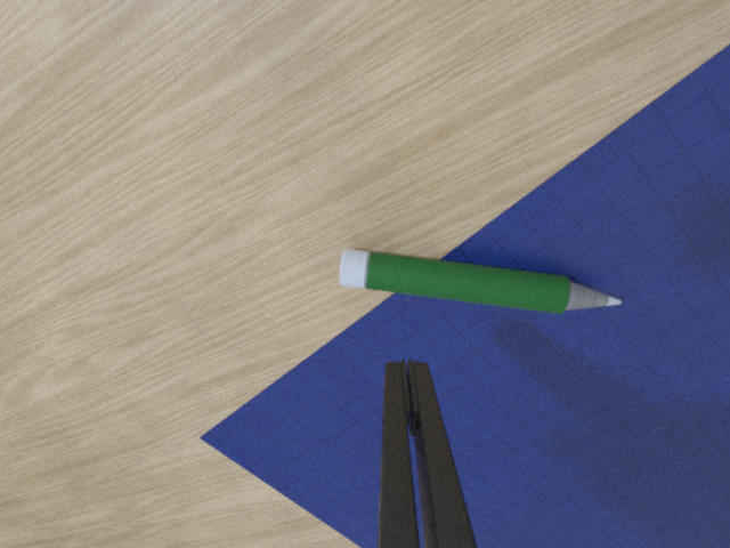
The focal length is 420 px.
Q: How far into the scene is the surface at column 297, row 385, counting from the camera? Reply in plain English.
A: I'd estimate 21.5 cm.
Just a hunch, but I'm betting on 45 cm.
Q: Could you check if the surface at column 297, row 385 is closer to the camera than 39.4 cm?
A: yes
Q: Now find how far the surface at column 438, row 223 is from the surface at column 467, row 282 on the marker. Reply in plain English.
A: I get 2.5 cm.
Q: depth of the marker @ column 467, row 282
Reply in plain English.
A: Approximately 15.8 cm.
